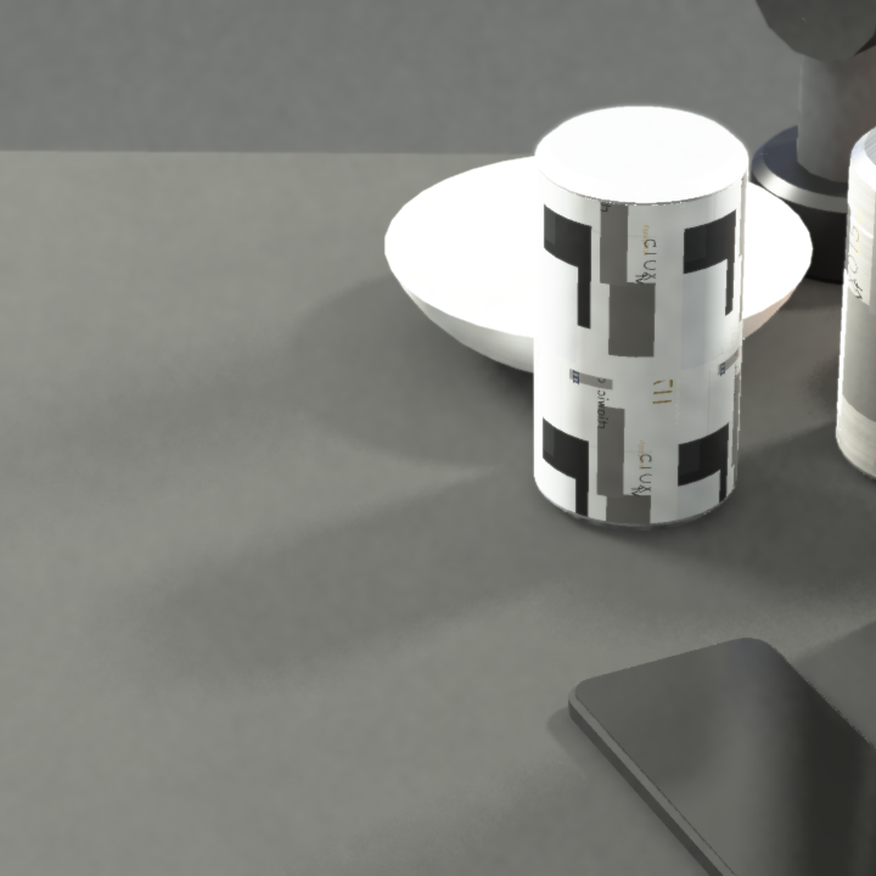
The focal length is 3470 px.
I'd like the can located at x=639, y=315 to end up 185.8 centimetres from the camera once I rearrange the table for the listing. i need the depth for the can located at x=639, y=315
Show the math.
Physical size ~ 6.5 cm
Opposite edges: (536, 318), (743, 319)
Size in the image = sqrt((743 - 536)**2 + (319 - 318)**2) = 207 px
Distance = focal length * physical size / size in the image = 3470 * 6.5 / 207 = 109.0 cm
